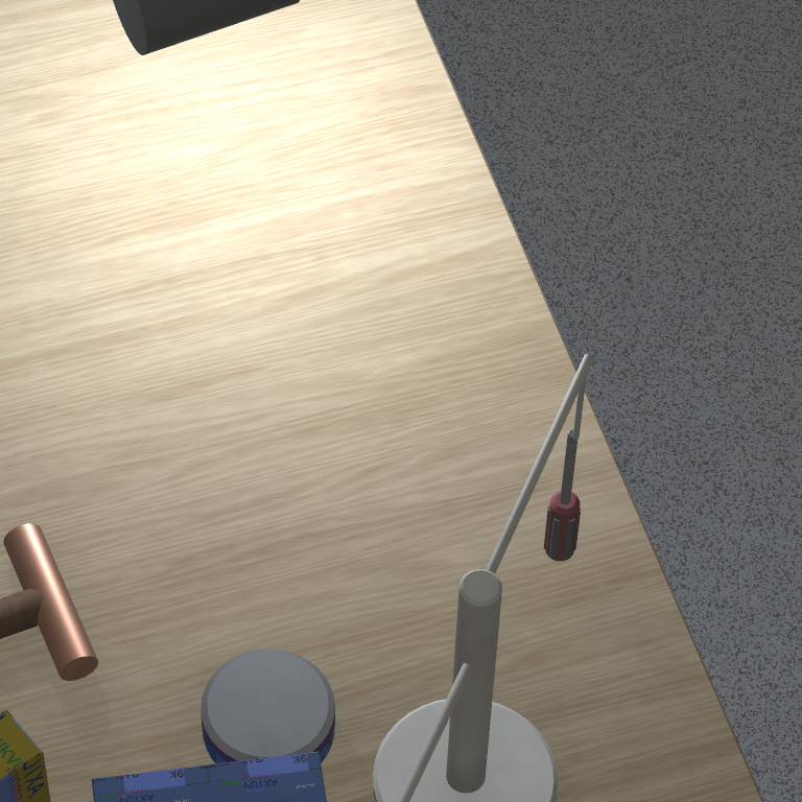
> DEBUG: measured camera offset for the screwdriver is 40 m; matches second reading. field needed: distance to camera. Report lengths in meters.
It looks closer to 1.94 m, so I'd double-check that 40 m.
